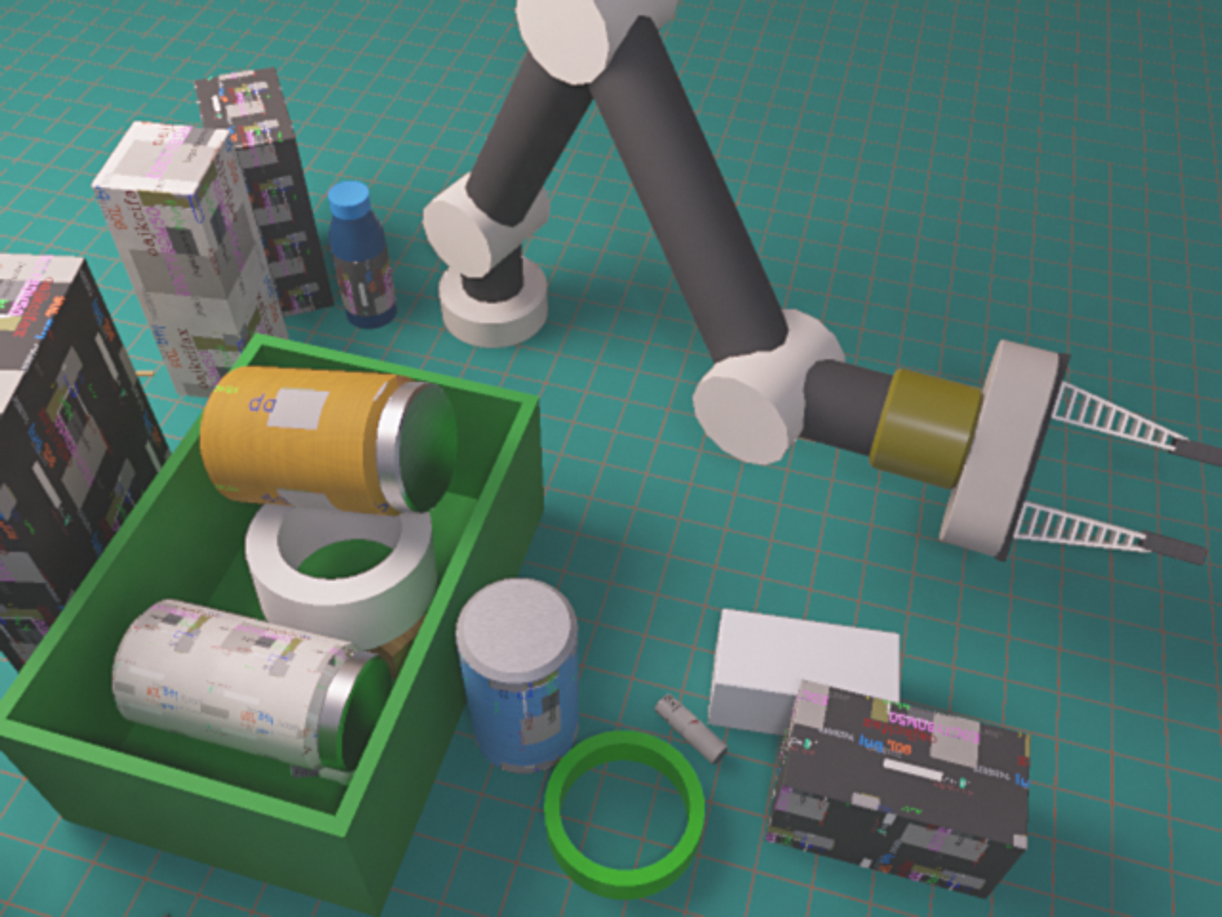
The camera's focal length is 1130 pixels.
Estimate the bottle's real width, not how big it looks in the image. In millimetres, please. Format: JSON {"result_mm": 40}
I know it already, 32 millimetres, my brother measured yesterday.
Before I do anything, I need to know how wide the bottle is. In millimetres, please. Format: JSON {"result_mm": 32}
